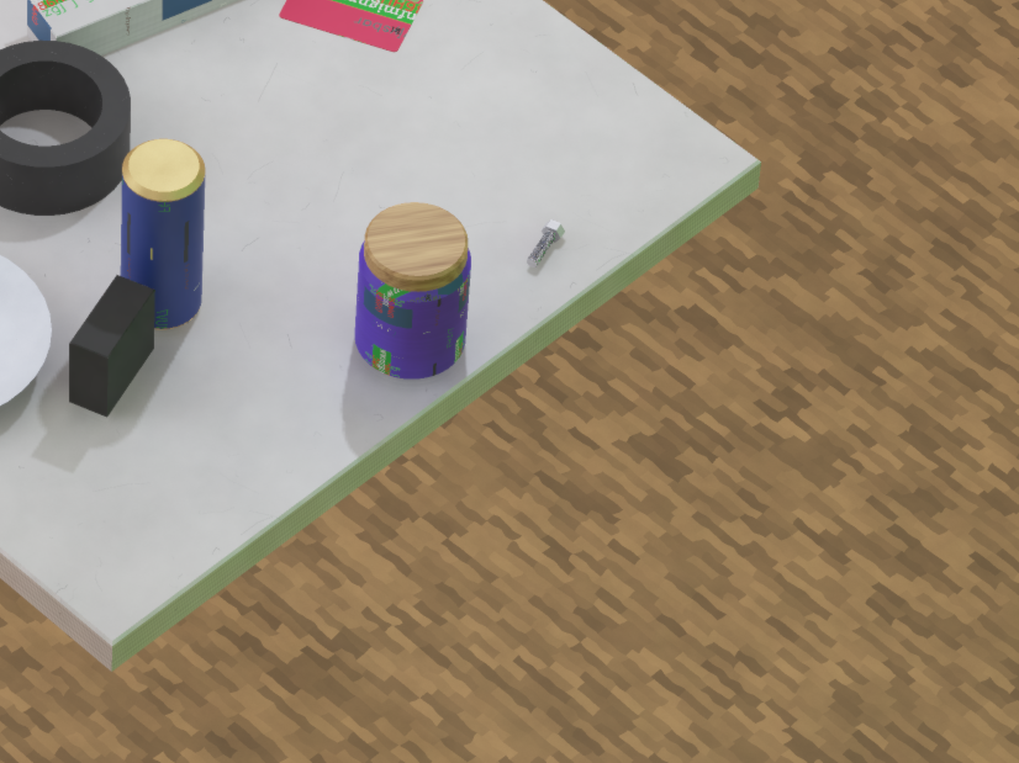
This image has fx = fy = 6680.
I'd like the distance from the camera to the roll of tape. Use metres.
around 4.36 m
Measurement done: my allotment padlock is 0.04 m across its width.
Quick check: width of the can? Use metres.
around 0.05 m
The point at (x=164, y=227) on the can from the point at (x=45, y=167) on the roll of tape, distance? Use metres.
around 0.14 m
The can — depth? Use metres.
around 4.25 m
